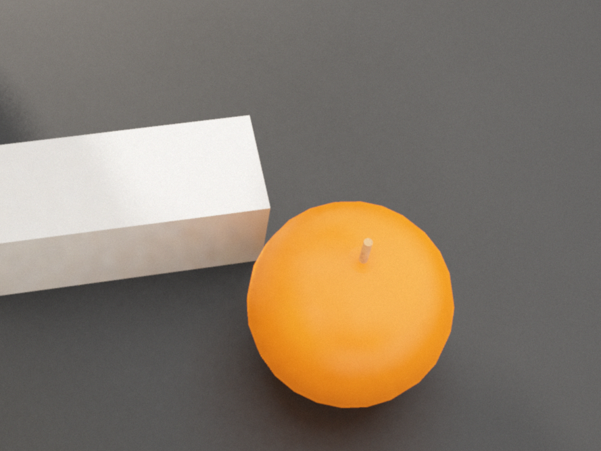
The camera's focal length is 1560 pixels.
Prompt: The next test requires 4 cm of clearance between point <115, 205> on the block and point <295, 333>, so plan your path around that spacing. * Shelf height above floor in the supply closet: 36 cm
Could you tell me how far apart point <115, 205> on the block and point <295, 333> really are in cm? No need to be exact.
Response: Roughly 7 cm.

